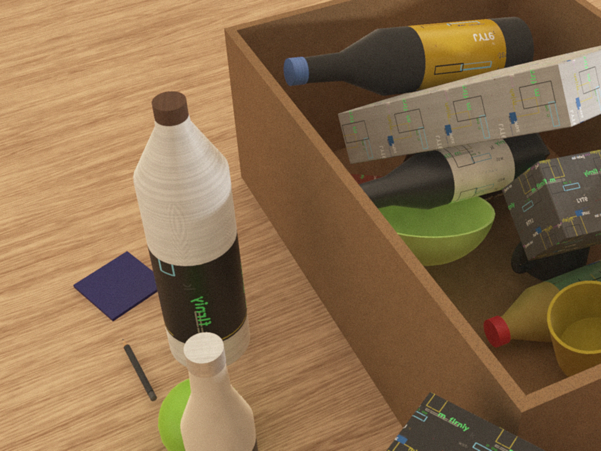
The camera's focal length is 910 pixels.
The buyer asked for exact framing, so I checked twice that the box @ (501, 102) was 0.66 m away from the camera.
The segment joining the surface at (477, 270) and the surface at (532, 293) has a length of 0.09 m.
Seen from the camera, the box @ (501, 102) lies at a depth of 0.66 m.
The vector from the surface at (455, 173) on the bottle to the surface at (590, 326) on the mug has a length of 0.16 m.
